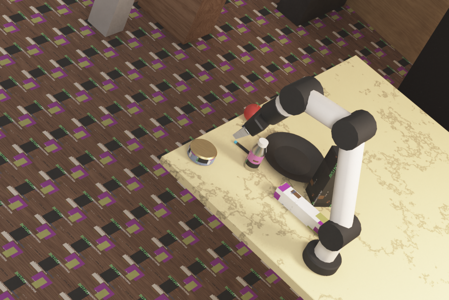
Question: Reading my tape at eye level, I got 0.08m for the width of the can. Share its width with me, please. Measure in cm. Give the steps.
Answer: Physical size ~ 8.0 cm (from the question)
There's nothing to calculate: the width is 8.0 cm.
